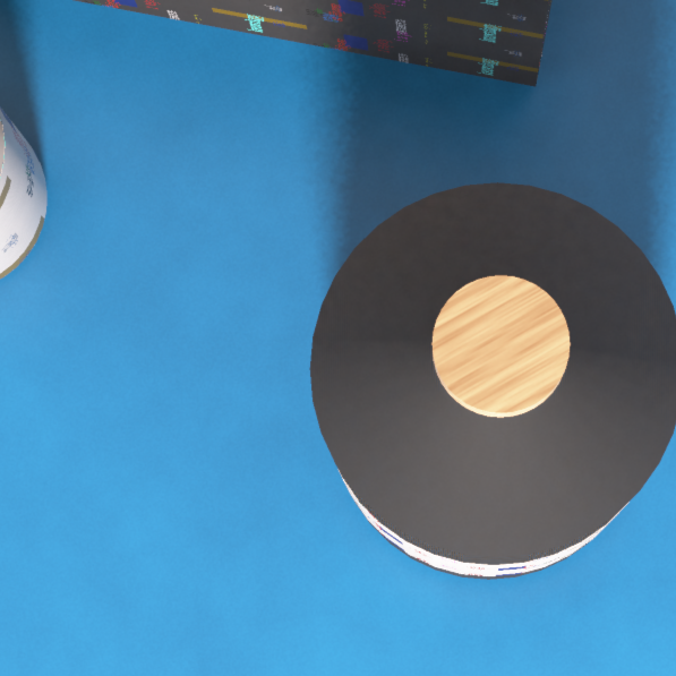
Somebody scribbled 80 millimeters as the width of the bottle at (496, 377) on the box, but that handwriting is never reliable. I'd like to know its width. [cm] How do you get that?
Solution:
Depth ≈ 107.0 cm
Opposite edges: (359, 507), (629, 237)
Apparent span = √((629 − 359)² + (507 − 237)²) = 382 px
Focal length ≈ 4570 px
Real span = depth × apparent span / focal length = 107.0 × 382 / 4570 = 8.9 cm
